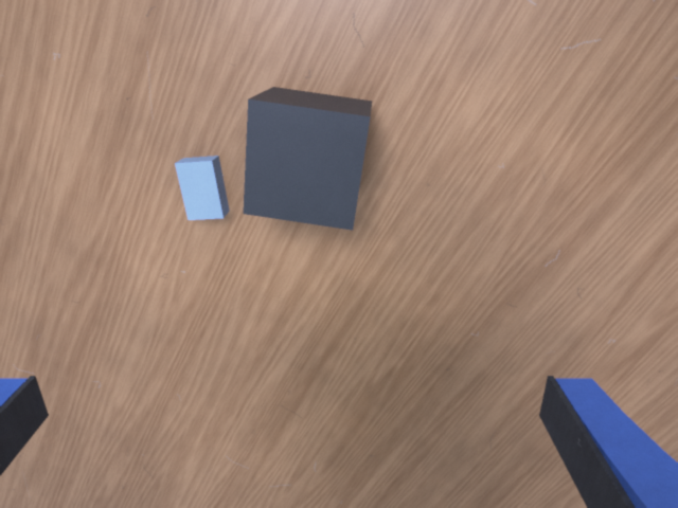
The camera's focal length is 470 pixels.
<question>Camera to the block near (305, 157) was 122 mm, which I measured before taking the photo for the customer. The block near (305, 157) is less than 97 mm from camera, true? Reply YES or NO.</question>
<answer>NO</answer>
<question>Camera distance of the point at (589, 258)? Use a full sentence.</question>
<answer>The camera is separated from the point at (589, 258) by 160 mm.</answer>
